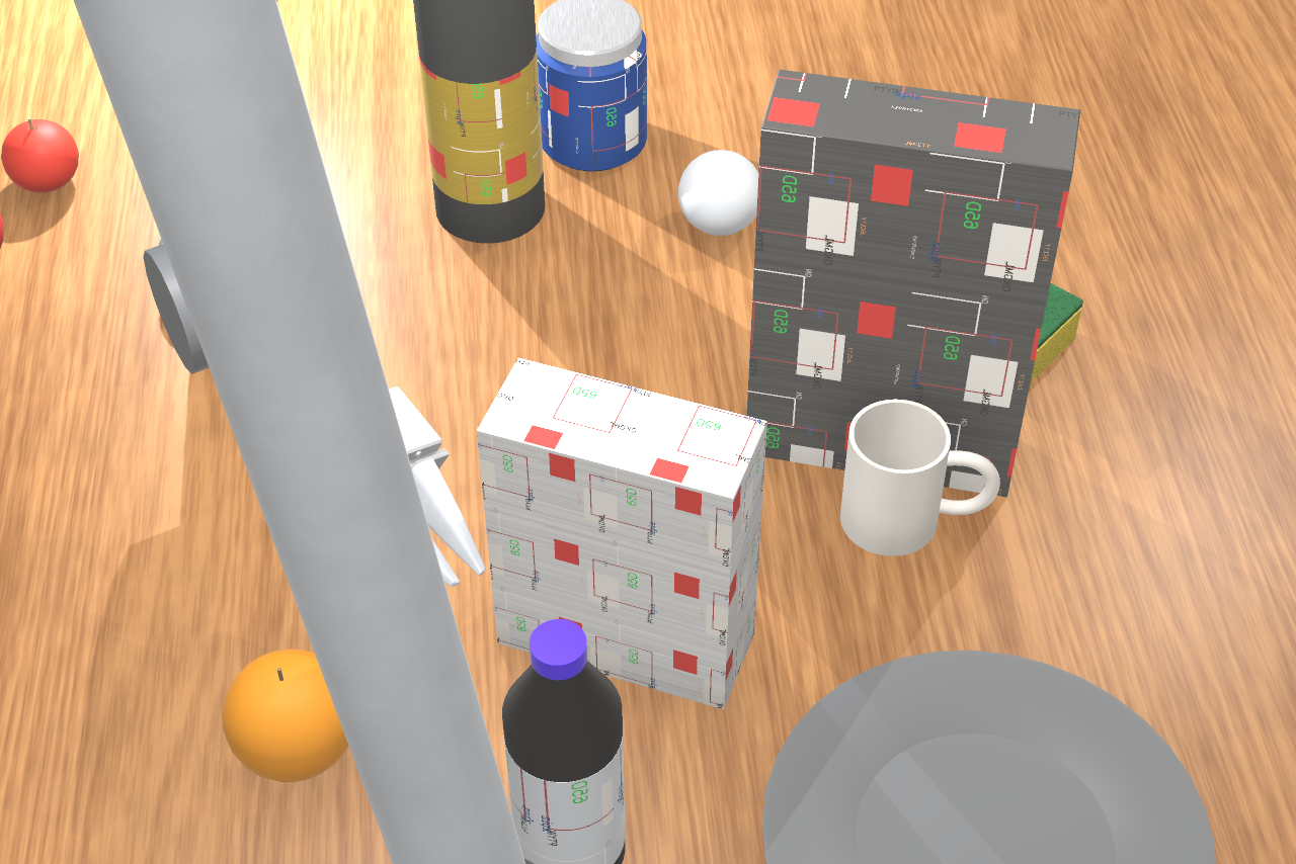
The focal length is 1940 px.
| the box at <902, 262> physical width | 0.18 meters |
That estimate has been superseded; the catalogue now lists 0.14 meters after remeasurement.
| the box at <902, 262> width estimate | 0.14 meters |
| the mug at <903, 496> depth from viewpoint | 0.96 meters |
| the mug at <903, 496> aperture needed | 0.07 meters |
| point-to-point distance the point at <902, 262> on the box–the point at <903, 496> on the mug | 0.12 meters |
